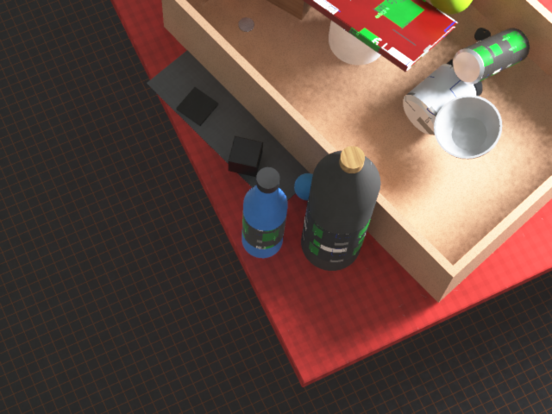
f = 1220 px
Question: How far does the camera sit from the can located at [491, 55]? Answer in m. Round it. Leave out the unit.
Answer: 1.8

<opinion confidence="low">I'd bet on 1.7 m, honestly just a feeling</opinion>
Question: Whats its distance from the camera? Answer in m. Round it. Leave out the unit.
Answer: 1.8

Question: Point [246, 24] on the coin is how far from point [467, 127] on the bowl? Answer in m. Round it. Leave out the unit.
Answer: 0.4

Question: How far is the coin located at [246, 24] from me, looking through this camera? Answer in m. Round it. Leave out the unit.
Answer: 1.9

